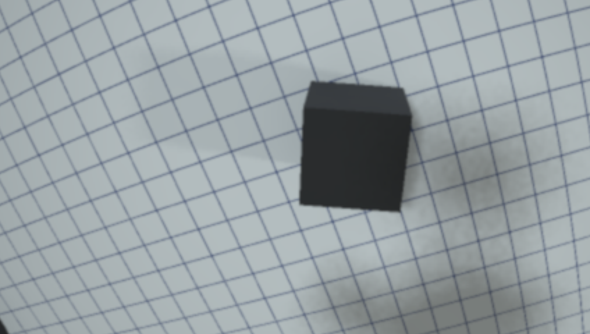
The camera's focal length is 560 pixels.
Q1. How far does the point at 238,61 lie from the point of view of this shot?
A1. I'd estimate 27 cm.

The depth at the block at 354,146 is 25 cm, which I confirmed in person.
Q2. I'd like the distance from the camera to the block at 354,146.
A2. The depth is 25 cm.

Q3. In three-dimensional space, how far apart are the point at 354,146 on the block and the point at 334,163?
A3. Straight line: 1.2 cm.

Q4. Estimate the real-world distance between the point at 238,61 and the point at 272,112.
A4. I get 3.2 cm.

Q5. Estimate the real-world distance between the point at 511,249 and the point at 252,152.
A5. Straight line: 16.2 cm.

